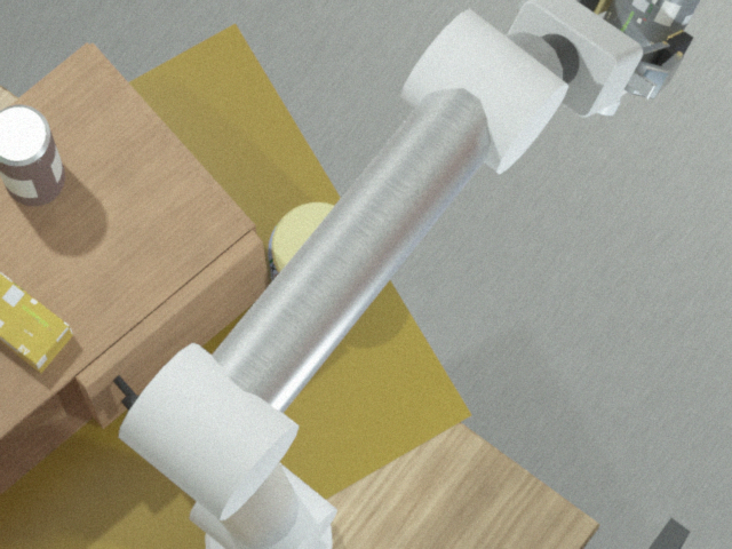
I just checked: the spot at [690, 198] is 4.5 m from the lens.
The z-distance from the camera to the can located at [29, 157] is 3 m.
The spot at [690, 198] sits 4.5 m from the camera.
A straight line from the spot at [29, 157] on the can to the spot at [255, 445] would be 0.61 m long.
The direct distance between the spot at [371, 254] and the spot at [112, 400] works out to 0.69 m.
